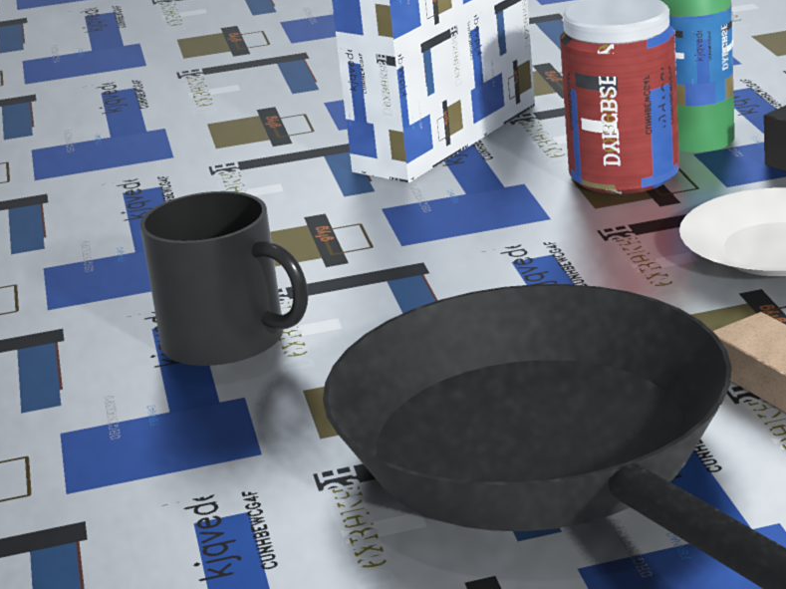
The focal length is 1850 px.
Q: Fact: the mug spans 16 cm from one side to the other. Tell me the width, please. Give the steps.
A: True size: about 16.0 cm, as given
No estimate is needed, so the answer is 16.0 cm.
